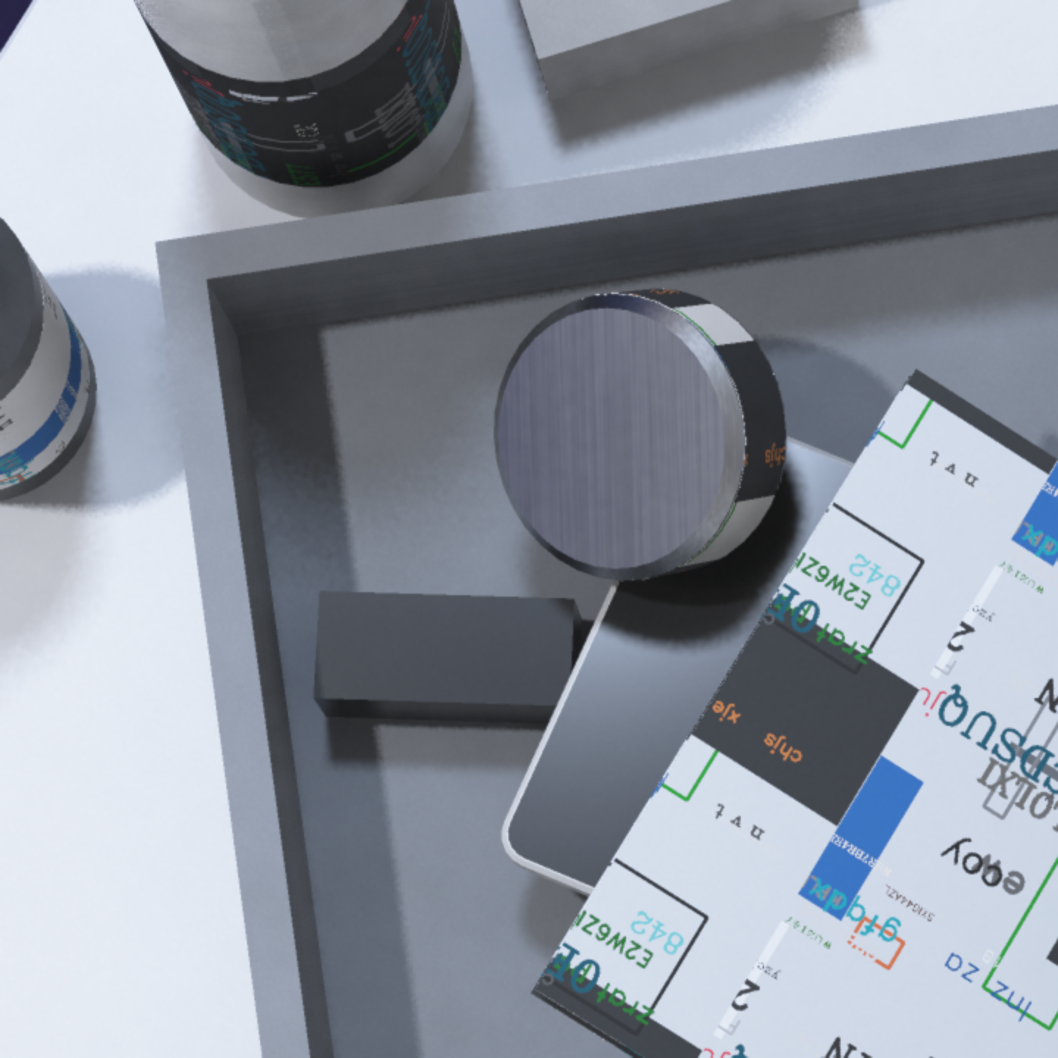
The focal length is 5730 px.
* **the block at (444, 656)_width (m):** 0.04
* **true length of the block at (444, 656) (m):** 0.08
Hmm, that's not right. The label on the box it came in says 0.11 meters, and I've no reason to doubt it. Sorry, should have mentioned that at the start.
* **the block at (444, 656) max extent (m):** 0.11
